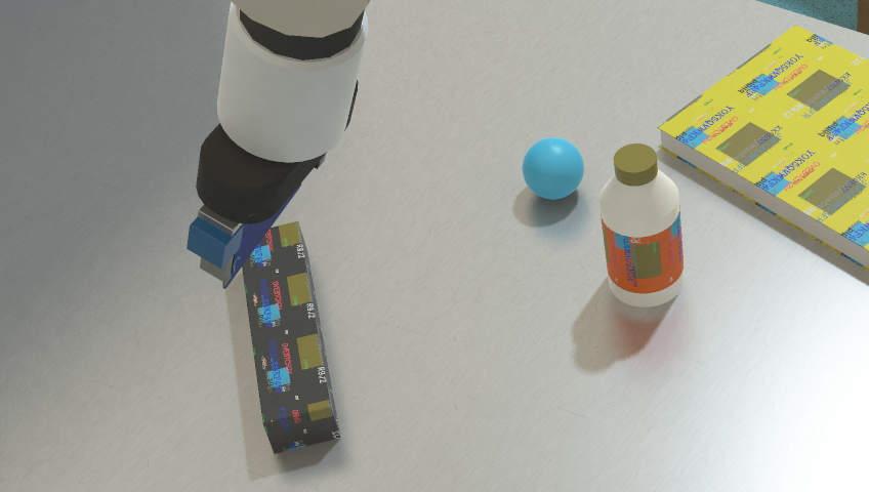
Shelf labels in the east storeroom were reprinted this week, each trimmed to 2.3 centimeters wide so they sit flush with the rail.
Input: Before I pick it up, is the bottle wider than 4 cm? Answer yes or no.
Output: yes
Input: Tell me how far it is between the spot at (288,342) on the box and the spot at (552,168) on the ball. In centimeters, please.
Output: 25 cm
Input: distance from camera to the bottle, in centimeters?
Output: 114.1 cm
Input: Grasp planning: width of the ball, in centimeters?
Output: 4.7 cm
